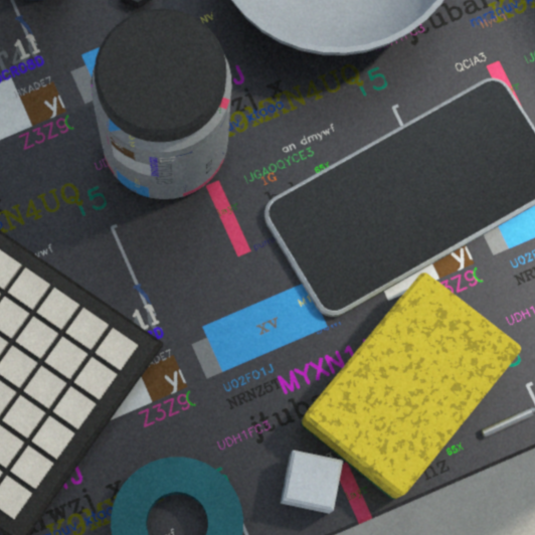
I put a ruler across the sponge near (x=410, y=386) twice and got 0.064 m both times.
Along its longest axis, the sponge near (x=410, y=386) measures 0.102 m.
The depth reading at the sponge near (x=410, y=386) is 0.757 m.
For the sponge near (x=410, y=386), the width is 0.064 m.
